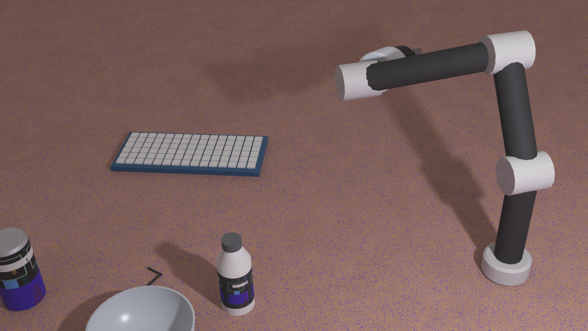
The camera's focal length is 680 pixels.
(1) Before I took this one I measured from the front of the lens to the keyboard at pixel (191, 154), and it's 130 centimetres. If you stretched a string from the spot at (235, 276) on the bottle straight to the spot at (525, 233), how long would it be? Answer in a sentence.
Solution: I get 41.6 centimetres.
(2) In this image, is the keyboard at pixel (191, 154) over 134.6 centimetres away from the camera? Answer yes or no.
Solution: no
